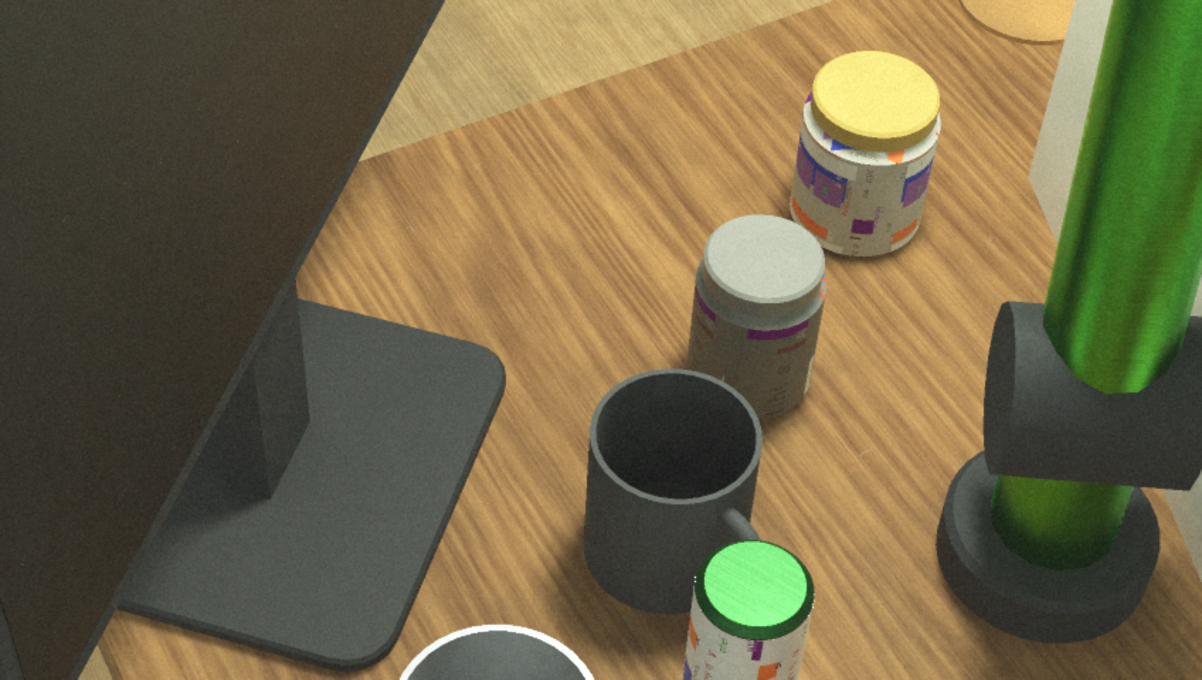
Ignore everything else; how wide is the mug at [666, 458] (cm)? 8.2 cm
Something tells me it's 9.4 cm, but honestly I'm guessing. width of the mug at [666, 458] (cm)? 8.2 cm
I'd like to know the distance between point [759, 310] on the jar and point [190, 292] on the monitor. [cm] 32.8 cm
